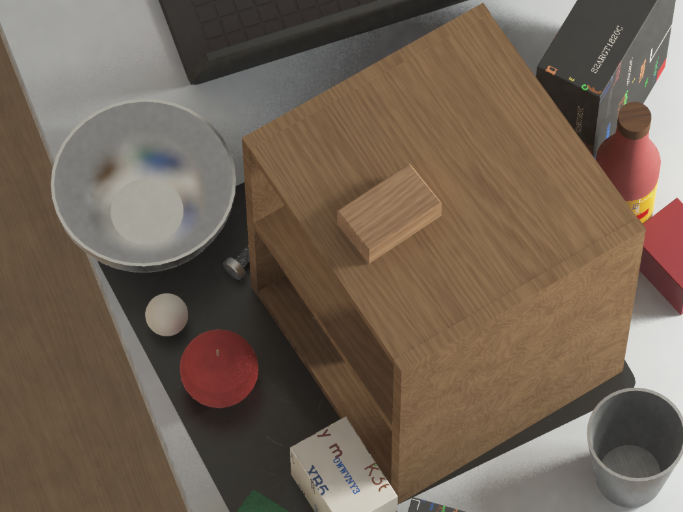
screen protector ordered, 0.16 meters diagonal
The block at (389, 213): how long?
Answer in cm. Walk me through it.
Depth: about 330.8 cm
Opposite edges: (350, 239), (428, 187)
Size in the image = sqrt((428 - 350)^2 + (239 - 187)^2) = 94 px
Focal length: about 3880 px
True size = depth * size in the image / focal length = 330.8 * 94 / 3880 = 8.0 cm
